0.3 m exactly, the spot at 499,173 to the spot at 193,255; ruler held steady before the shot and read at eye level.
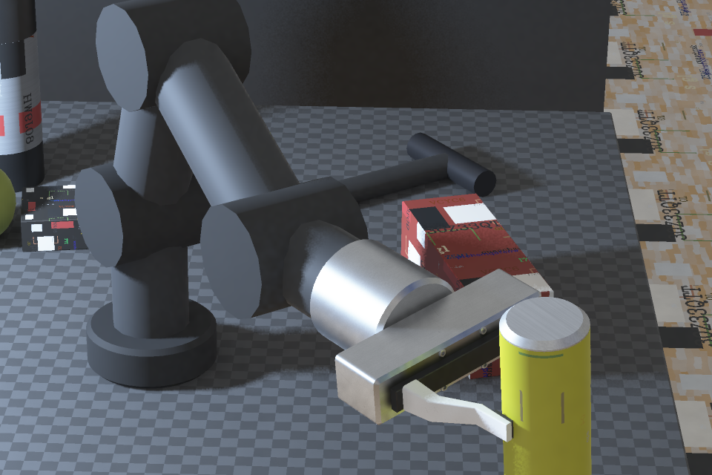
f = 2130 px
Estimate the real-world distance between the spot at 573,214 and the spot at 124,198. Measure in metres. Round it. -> 0.5 m
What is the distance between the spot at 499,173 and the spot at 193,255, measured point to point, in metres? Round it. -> 0.3 m
